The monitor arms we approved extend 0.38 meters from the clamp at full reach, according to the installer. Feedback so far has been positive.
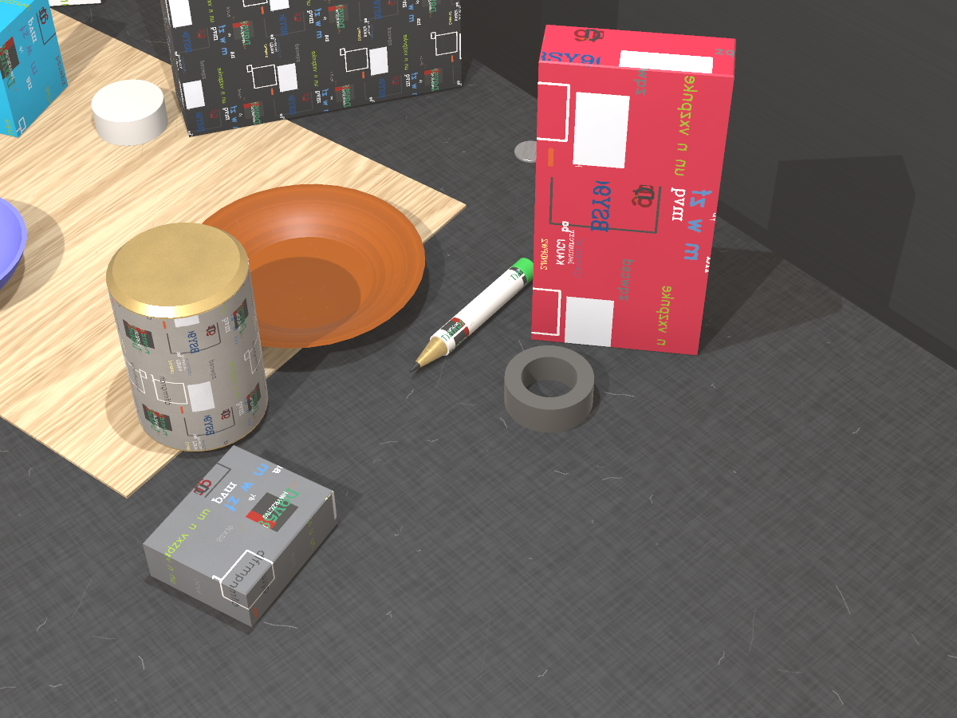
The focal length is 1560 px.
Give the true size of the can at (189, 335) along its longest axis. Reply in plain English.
around 0.13 meters
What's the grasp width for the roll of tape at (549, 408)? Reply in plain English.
Approximately 0.05 meters.
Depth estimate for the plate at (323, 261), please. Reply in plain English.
It's roughly 0.97 meters from the lens.
